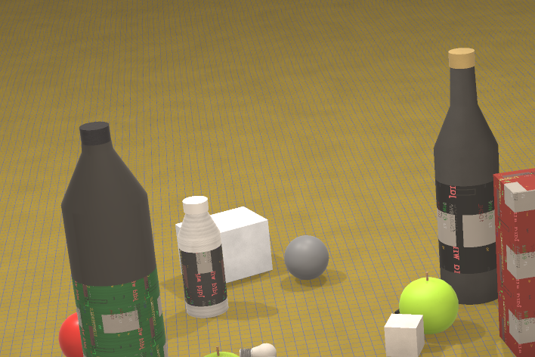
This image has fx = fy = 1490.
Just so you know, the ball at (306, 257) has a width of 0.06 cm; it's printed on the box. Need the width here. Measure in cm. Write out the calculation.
0.06 cm can't be right, so I'll go by the picture.
Depth ~ 186.8 cm
Opposite edges: (284, 257), (328, 257)
Size in pixels = 328 - 284 = 44 px
Real size = depth * size in pixels / focal length = 186.8 * 44 / 1490 = 5.5 cm
